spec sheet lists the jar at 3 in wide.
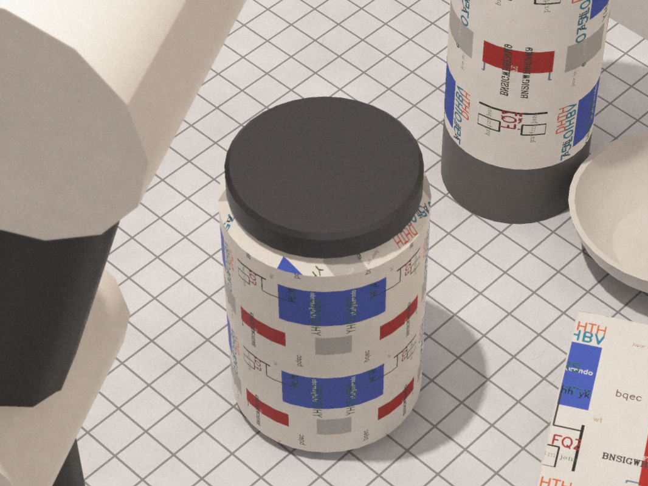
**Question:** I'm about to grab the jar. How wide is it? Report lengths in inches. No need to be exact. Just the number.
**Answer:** 3

